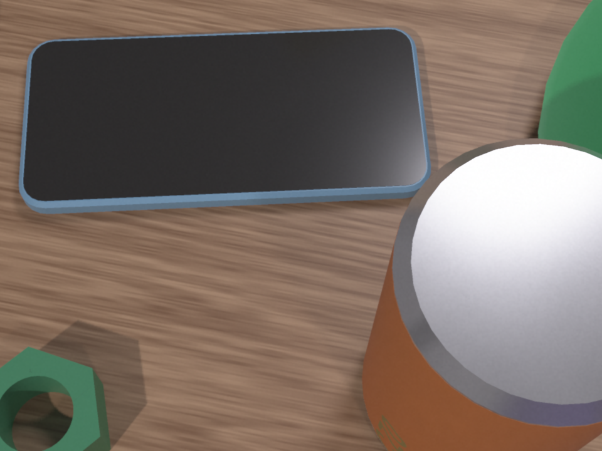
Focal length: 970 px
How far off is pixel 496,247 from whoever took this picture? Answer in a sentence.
In camera coordinates, pixel 496,247 has a depth of 23 cm.

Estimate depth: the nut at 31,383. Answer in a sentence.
The nut at 31,383 has a depth from the camera of 31.2 cm.

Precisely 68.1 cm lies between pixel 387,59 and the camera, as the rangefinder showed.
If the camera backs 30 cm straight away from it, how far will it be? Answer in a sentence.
Going by the figure you gave, it's 98.1 cm.

